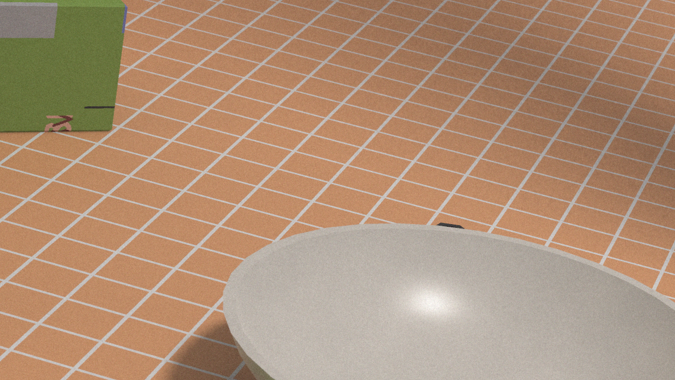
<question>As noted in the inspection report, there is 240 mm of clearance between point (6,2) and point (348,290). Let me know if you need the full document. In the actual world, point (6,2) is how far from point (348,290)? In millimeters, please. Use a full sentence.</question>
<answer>The Euclidean distance from point (6,2) to point (348,290) measures 240 millimetres.</answer>
